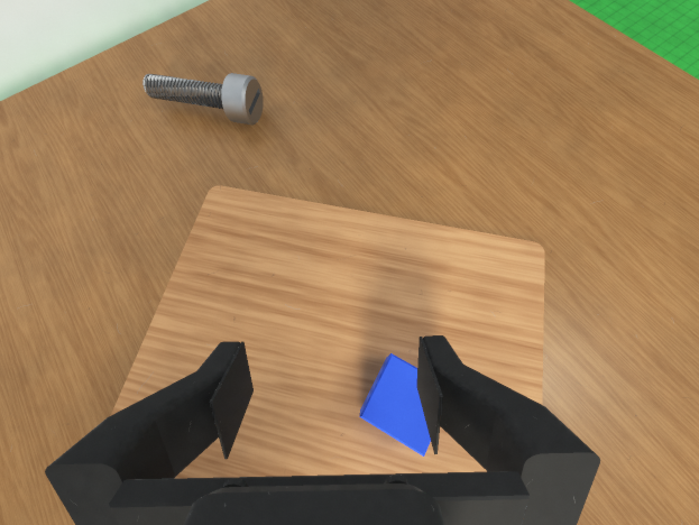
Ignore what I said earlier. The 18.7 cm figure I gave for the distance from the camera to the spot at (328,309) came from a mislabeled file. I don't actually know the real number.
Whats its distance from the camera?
22.4 cm.

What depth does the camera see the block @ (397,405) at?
16.7 cm.

